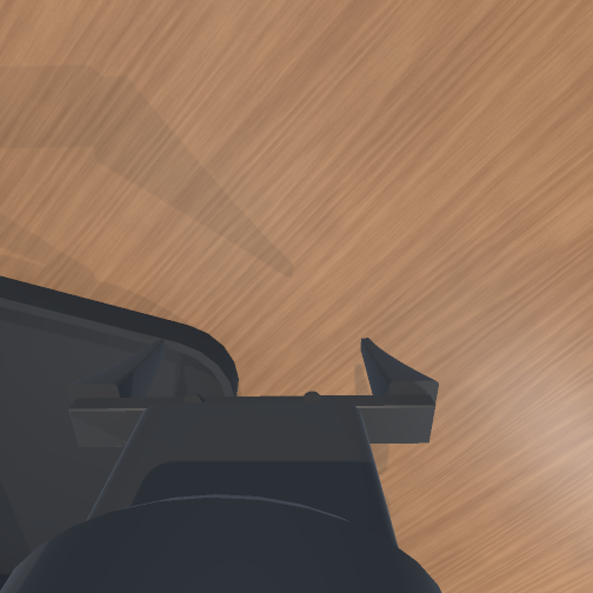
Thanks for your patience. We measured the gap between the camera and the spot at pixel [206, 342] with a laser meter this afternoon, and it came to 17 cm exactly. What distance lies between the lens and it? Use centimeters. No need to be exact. 17 cm
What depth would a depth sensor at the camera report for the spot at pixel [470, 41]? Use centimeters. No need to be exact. ~14 cm
